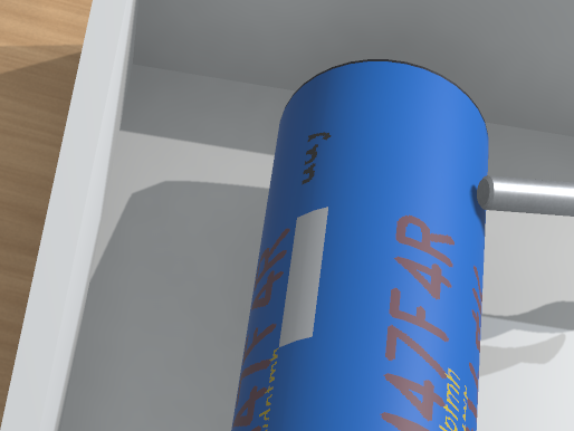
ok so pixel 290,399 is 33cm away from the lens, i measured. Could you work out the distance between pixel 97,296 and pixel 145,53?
5.6cm

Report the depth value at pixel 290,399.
33cm

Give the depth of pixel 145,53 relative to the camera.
42.5cm

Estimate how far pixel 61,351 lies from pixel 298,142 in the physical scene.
6.3cm

